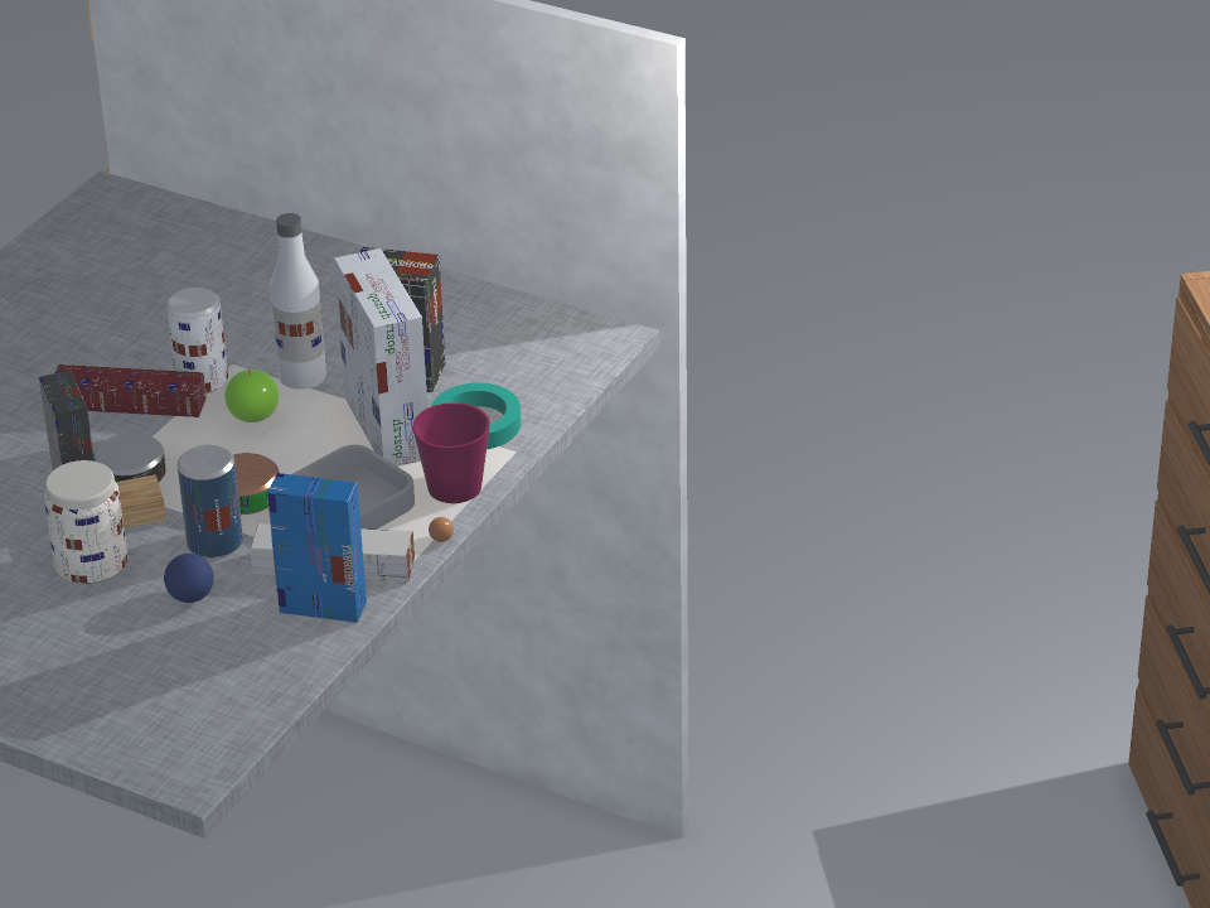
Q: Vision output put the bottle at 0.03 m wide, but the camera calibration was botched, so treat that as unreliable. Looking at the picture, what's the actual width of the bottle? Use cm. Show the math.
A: Distance from the camera ≈ 395.5 cm
Edge pixels: (271, 303), (319, 299)
Size in the image = √((319 − 271)² + (303 − 299)²) = 48 px
Focal length ≈ 3210 px
Real size = distance from the camera × size in the image ÷ focal length = 395.5 × 48 ÷ 3210 = 5.9 cm
